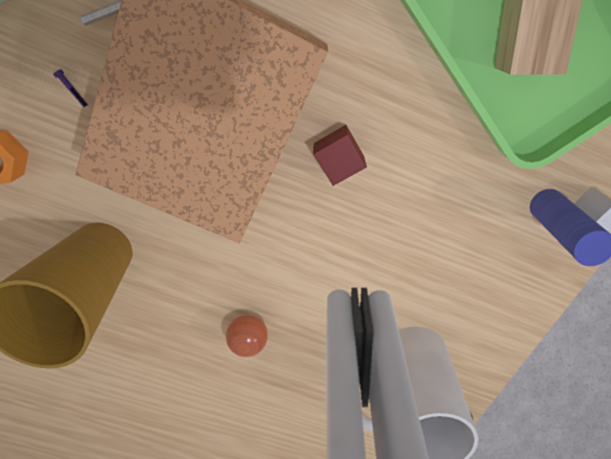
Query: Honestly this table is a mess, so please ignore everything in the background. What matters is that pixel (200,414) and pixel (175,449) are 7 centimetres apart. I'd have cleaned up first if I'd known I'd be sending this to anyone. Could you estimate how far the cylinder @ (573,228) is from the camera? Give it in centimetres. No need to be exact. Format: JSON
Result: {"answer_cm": 35}
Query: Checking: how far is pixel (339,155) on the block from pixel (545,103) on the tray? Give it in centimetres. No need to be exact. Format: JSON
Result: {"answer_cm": 17}
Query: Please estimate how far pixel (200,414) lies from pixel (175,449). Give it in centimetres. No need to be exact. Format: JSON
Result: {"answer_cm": 7}
